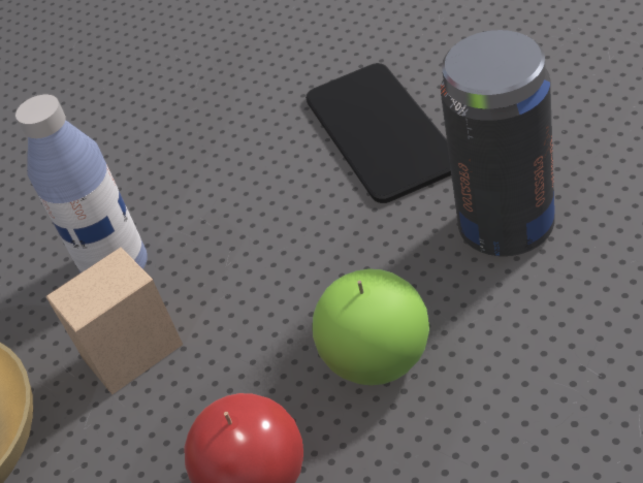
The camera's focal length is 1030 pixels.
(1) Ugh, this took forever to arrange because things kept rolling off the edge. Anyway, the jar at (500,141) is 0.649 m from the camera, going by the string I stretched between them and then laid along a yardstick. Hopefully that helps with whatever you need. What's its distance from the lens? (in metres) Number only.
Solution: 0.649
